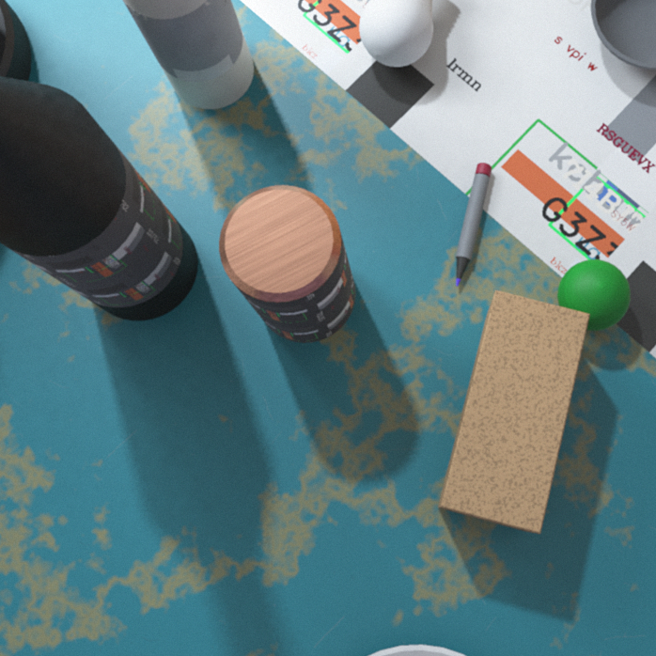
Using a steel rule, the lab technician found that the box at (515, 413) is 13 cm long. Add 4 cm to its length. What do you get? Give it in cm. 17
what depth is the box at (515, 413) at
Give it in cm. 49.9
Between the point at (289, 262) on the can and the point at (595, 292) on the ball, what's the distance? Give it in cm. 19.4
